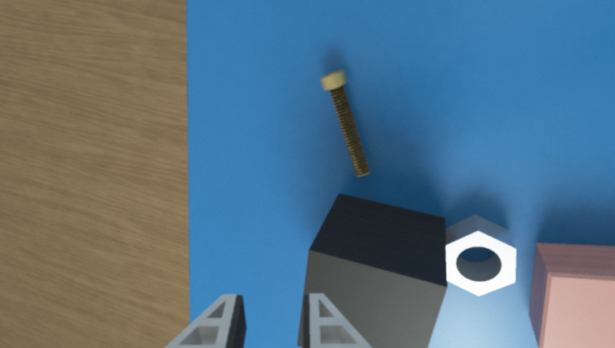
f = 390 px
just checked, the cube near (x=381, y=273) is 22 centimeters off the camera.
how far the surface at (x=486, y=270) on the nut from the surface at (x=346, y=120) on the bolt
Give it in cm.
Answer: 14.6
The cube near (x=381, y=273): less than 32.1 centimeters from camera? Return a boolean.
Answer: true
